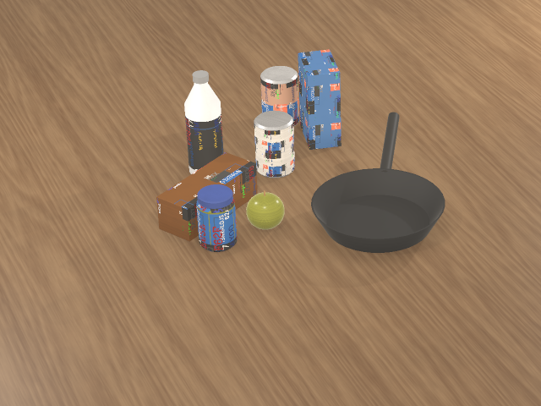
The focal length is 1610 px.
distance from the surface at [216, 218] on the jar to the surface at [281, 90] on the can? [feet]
Approximately 1.5 feet.
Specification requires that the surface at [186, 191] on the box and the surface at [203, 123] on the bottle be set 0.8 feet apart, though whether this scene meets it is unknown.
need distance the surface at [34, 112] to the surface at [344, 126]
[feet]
Approximately 2.1 feet.
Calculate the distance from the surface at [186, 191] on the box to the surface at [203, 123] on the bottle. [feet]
Approximately 0.6 feet.
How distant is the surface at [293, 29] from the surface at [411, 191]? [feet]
Approximately 2.5 feet.
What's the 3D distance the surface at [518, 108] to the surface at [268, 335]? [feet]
Approximately 2.9 feet.
